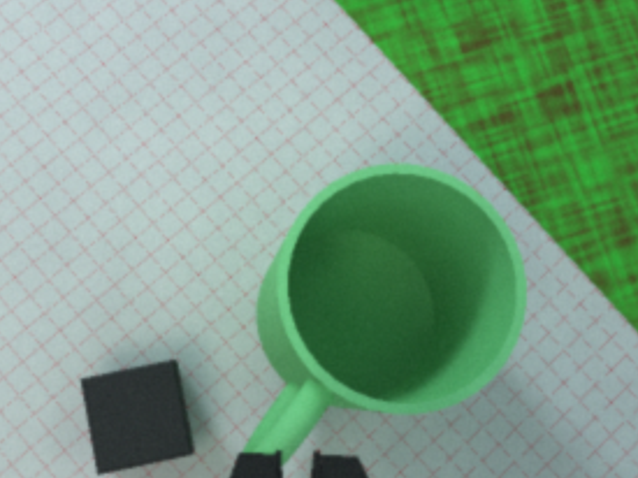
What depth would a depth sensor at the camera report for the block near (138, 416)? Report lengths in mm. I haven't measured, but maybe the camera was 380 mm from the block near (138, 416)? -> 264
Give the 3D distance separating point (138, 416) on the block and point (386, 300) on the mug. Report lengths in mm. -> 108
